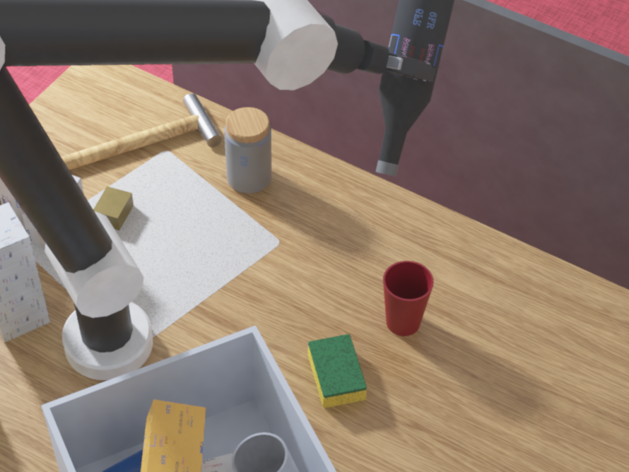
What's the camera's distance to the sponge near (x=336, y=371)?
Its depth is about 1.85 metres.
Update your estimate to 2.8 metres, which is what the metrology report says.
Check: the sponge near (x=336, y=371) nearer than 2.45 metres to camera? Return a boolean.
false
